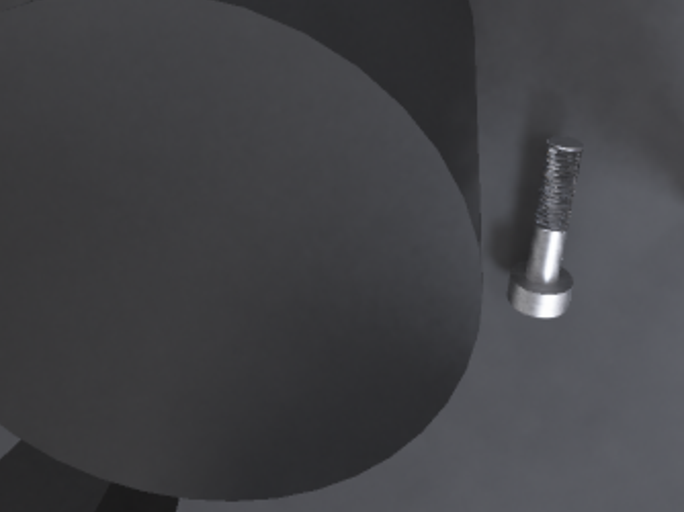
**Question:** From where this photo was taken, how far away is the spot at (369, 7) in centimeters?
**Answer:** Around 5.3 centimetres.

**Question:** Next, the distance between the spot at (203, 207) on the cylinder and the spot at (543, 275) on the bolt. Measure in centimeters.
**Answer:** ~8.4 centimetres

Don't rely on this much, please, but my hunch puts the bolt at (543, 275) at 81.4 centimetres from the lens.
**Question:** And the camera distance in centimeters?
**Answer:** Around 11.9 centimetres.

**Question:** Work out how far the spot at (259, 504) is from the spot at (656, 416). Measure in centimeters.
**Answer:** Straight line: 9.1 centimetres.

